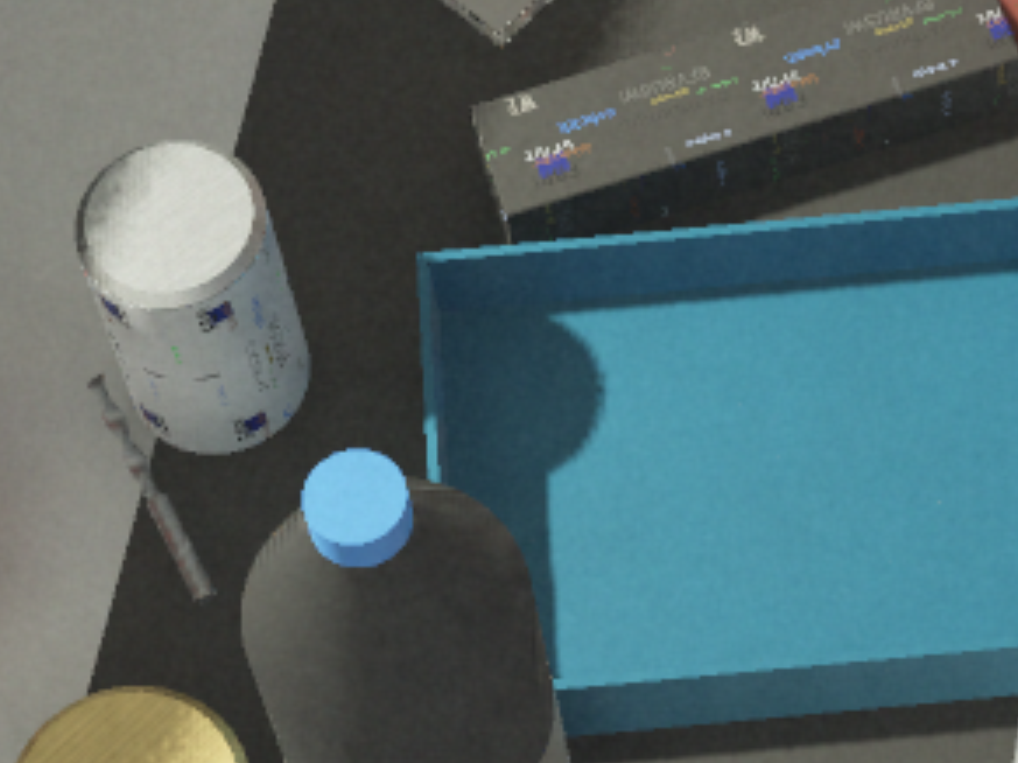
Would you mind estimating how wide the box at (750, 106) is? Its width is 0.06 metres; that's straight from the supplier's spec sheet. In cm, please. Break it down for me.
Actual span ≈ 6.0 cm (as stated)
So the width is 6.0 cm.
